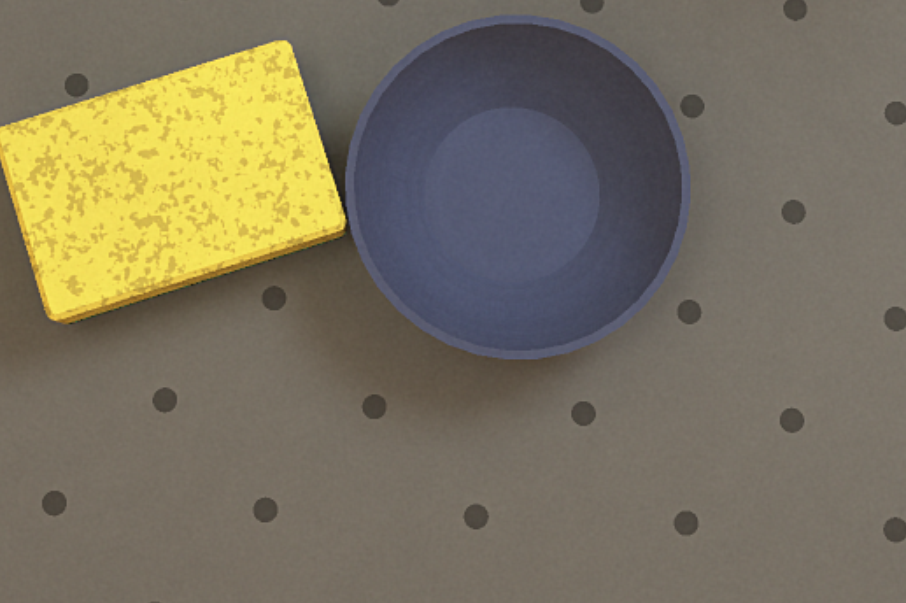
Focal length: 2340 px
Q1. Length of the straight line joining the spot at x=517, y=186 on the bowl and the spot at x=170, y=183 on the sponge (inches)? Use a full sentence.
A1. The straight-line distance between the spot at x=517, y=186 on the bowl and the spot at x=170, y=183 on the sponge is 4.9 in.

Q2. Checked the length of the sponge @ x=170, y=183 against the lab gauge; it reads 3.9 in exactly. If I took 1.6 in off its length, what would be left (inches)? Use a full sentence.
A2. That comes to 2.3 in.

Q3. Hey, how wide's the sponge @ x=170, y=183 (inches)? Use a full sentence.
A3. The sponge @ x=170, y=183 measures 2.6 in across.

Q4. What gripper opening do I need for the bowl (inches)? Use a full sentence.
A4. The span of the bowl from edge to edge is 4.4 in.

